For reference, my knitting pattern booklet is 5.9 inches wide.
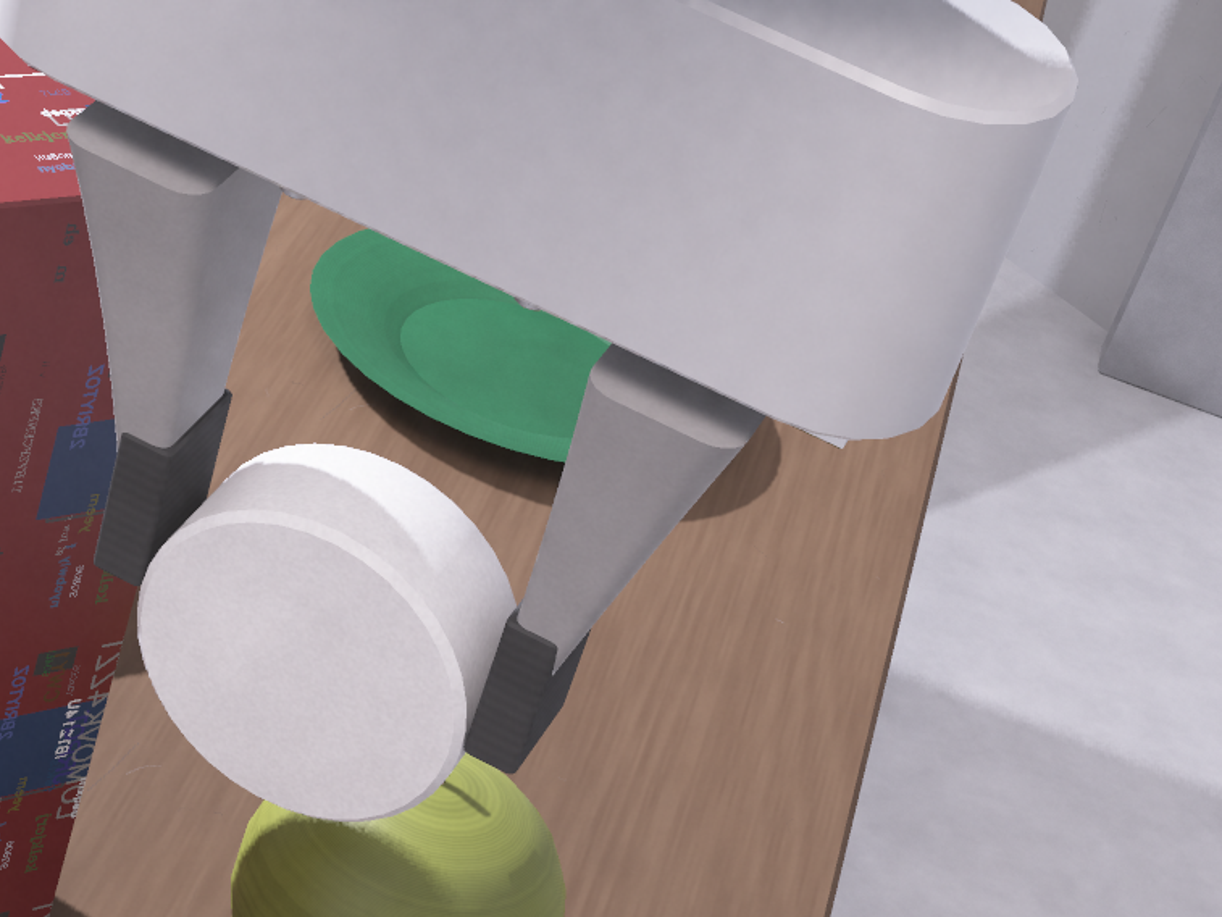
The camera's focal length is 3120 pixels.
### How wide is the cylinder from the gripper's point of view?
2 inches

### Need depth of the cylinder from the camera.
17.4 inches

